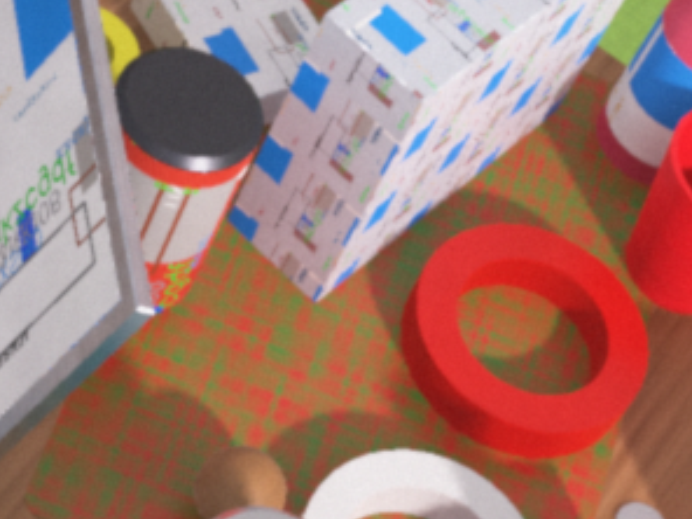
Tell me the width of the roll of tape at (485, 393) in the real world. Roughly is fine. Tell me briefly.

Probably around 11 centimetres.

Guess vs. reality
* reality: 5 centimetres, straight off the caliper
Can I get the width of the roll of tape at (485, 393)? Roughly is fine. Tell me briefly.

Based on your figure, 5 centimetres.

